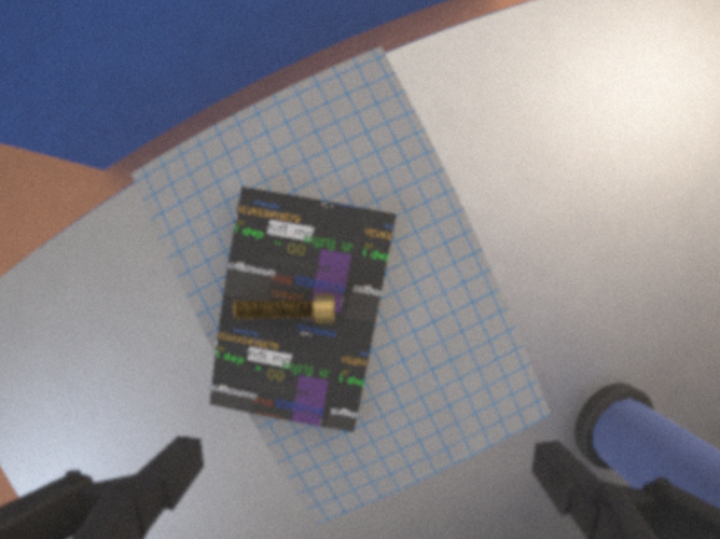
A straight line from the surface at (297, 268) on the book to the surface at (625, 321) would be 32 centimetres long.
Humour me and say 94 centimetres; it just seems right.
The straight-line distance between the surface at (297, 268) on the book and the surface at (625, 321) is 32 centimetres.
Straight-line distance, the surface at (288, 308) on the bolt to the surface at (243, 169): 13 centimetres.
